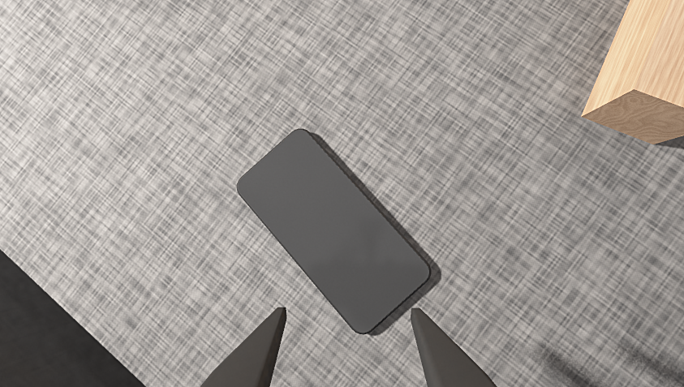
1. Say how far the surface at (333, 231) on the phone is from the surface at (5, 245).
About 27cm.
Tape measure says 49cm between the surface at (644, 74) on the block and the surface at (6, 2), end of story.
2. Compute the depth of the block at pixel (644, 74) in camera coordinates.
About 19.2cm.
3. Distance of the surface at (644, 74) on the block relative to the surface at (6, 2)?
49cm.
